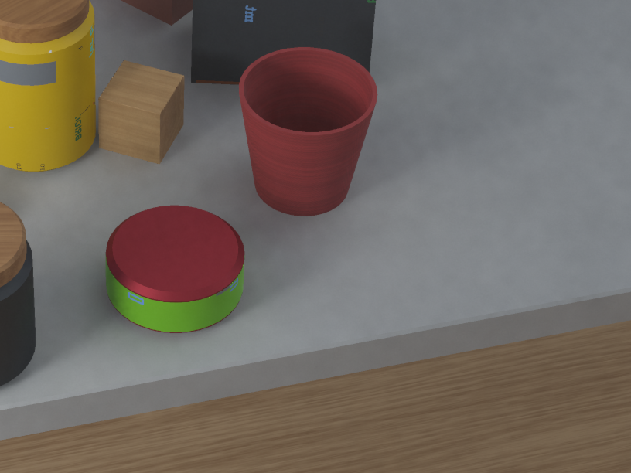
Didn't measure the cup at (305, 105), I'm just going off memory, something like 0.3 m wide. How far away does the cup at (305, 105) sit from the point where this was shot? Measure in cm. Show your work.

Physical size ≈ 8.0 cm
Edges: (242, 111), (361, 149)
Size in the image = √((361 − 242)² + (149 − 111)²) = 125 px
Focal length ≈ 2230 px
Depth = focal length × physical size / size in the image = 2230 × 8.0 / 125 = 142.7 cm
